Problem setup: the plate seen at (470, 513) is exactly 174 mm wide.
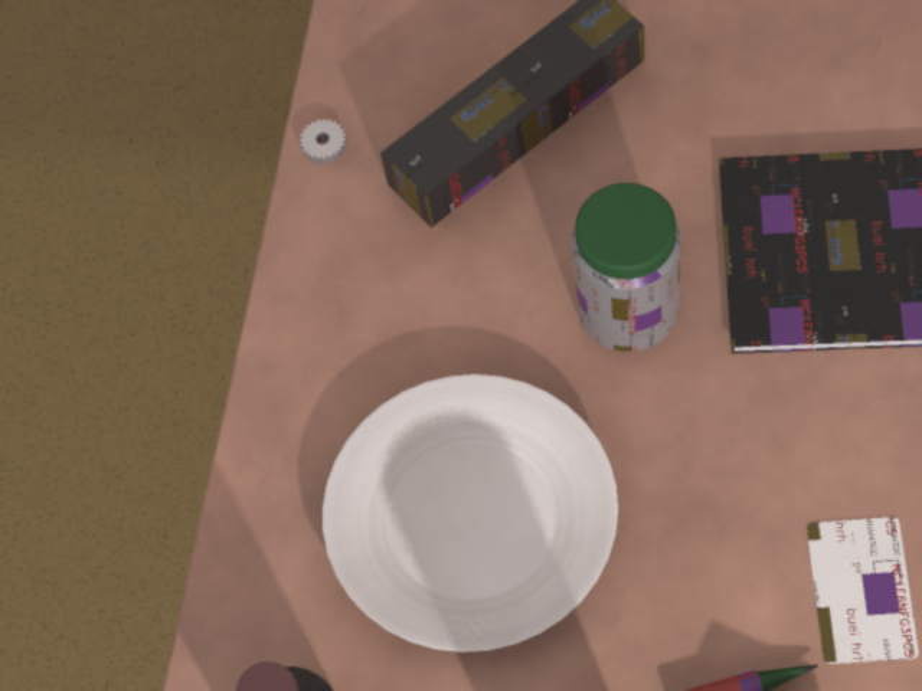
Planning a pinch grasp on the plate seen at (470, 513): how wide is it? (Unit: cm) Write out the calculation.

Real size ~ 17.4 cm (your figure)
There's nothing to calculate: the width is 17.4 cm.
